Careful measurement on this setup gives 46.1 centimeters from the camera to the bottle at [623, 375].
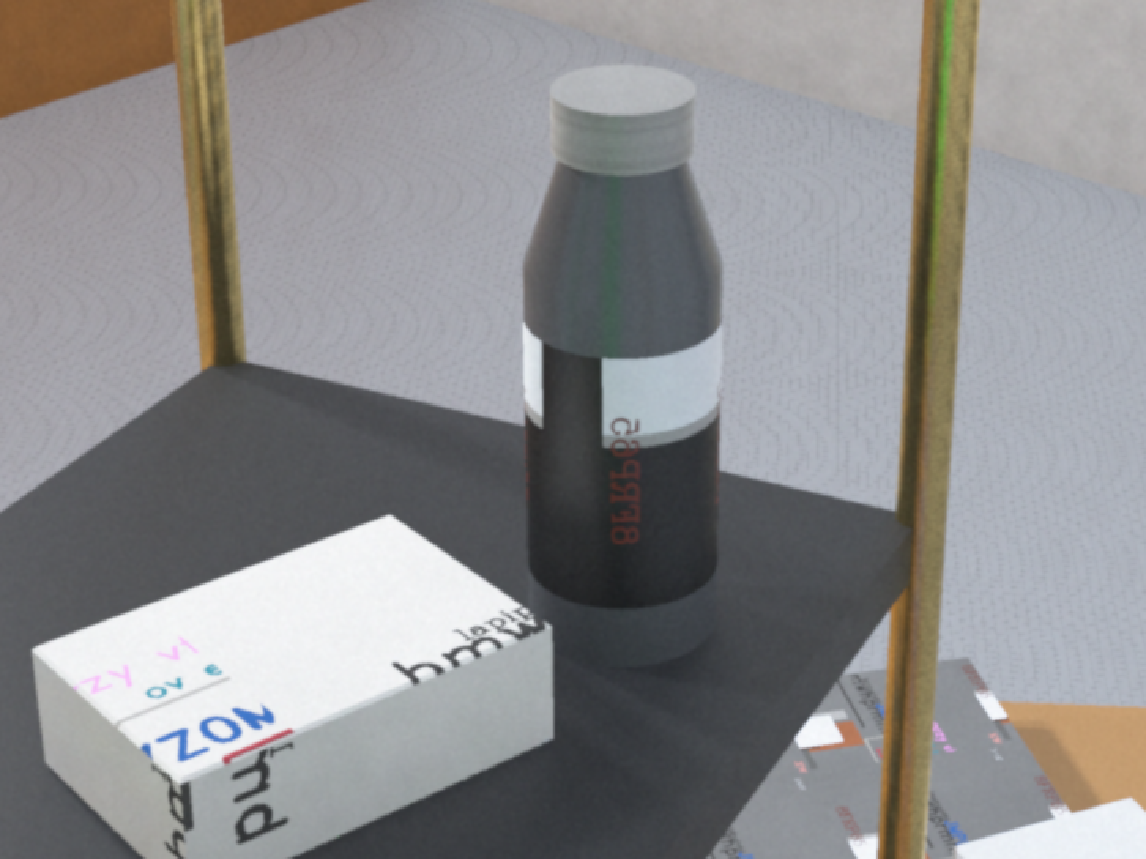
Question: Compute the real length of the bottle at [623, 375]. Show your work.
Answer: Depth ≈ 46.1 cm (as stated)
Opposite edges: (623, 65), (623, 665)
Size in pixels = 665 − 65 = 600 px
Focal length ≈ 2540 px
True size = depth × size in pixels ÷ focal length = 46.1 × 600 ÷ 2540 = 10.9 cm
